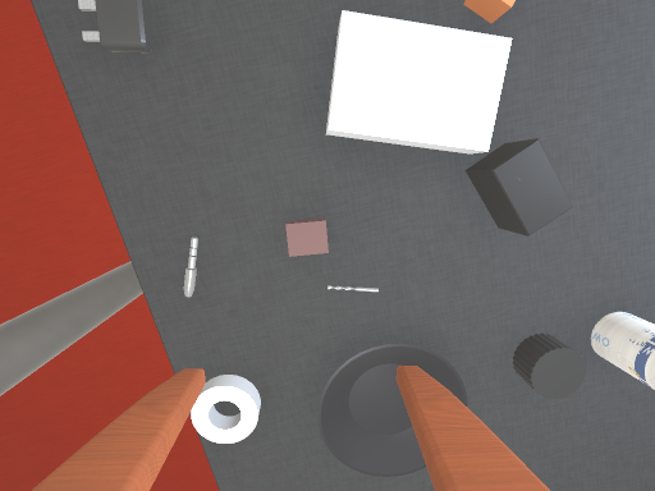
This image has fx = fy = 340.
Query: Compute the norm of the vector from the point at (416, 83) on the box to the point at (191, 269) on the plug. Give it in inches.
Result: 10 in
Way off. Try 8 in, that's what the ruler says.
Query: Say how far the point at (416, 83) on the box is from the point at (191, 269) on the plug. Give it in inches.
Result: 8 in
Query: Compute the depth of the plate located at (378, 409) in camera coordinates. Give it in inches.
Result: 12 in
